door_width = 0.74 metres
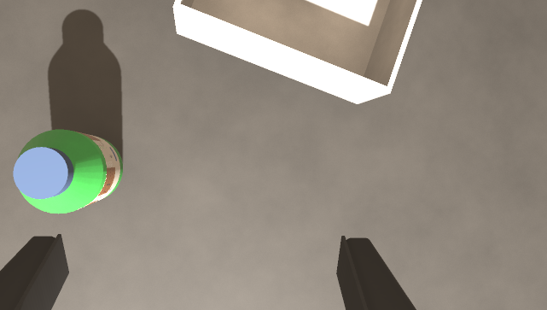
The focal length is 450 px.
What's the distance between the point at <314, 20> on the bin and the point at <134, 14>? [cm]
15.7
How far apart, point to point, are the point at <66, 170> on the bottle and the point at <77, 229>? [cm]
13.4
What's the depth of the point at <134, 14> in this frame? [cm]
38.2
